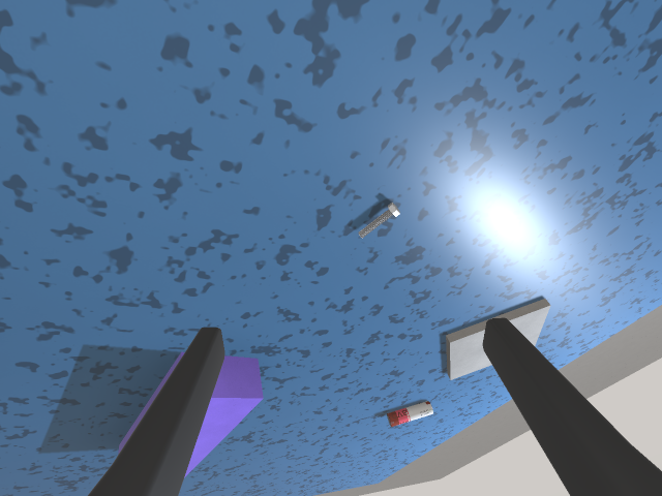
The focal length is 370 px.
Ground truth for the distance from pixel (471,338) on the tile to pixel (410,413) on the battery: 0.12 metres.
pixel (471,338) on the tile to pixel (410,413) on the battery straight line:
0.12 metres
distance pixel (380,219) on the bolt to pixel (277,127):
0.06 metres
